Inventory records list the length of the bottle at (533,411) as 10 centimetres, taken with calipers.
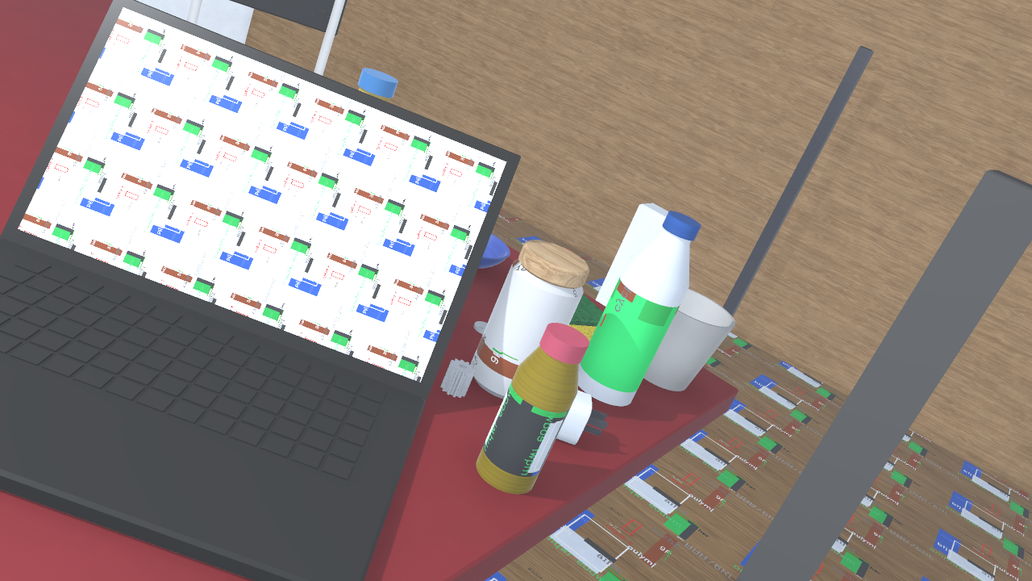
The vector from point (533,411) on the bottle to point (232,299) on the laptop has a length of 19 centimetres.
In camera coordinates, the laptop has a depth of 51 centimetres.
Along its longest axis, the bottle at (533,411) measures 10 centimetres.
